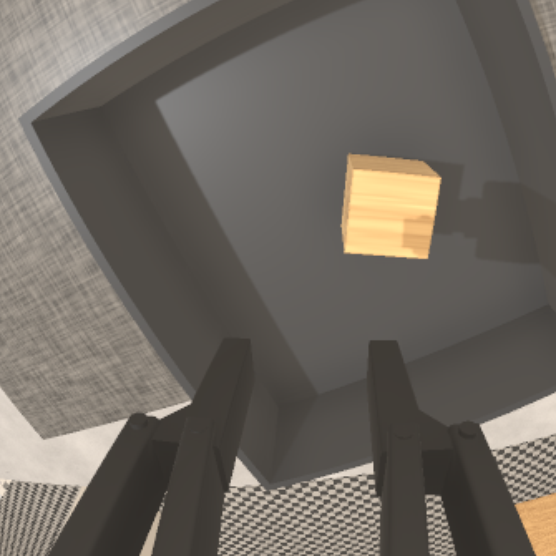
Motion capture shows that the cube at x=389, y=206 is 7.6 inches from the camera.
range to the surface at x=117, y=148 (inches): 8.9
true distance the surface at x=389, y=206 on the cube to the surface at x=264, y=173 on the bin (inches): 2.8
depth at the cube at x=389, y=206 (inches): 7.6
